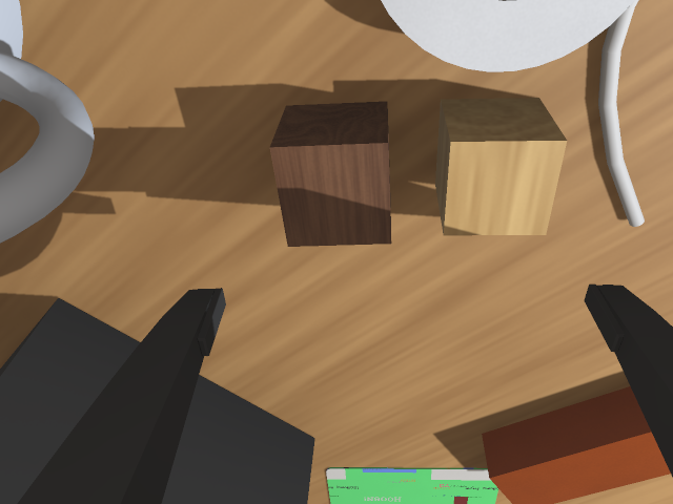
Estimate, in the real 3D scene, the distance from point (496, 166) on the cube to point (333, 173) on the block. 3.9 centimetres
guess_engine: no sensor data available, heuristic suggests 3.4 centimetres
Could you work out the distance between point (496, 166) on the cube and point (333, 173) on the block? 3.9 centimetres
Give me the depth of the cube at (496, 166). 12.2 centimetres
